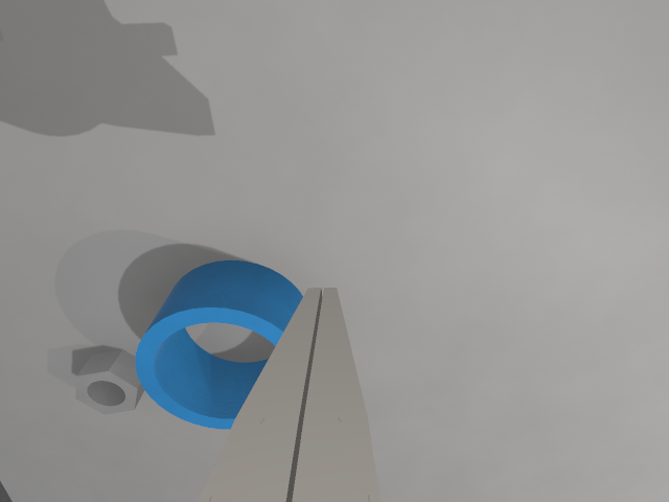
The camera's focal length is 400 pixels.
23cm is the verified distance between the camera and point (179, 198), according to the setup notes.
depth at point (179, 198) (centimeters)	23
